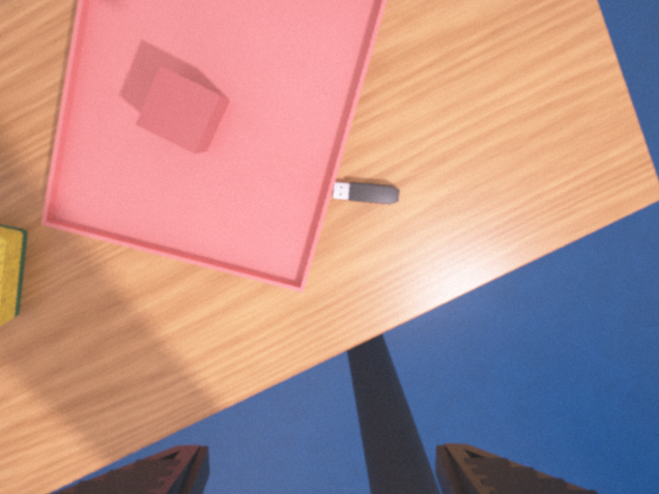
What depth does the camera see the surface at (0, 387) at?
That's 40.8 centimetres.
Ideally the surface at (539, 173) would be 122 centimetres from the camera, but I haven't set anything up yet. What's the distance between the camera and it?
The camera is 38.5 centimetres from the surface at (539, 173).
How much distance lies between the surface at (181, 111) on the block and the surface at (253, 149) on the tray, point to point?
Around 6.4 centimetres, point to point.
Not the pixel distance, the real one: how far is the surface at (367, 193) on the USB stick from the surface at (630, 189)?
About 21.2 centimetres.
